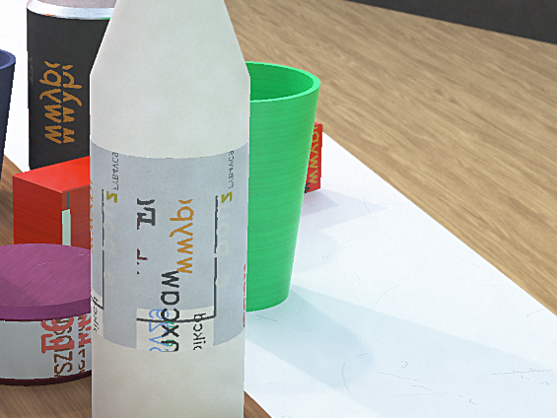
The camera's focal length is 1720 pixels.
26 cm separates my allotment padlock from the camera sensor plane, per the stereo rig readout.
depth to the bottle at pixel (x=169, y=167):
61.8 cm
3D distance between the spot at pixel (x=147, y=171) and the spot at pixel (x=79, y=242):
23.2 cm
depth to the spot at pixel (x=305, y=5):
513.9 cm
